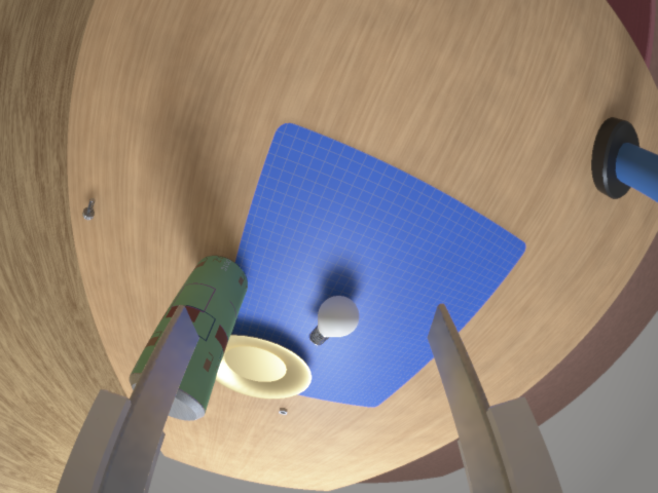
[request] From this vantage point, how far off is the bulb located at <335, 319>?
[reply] Around 215 millimetres
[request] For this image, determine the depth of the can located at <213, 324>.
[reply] Around 164 millimetres
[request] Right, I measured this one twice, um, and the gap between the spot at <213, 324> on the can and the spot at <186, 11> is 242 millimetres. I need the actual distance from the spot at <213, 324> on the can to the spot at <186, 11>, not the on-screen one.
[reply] 242 millimetres
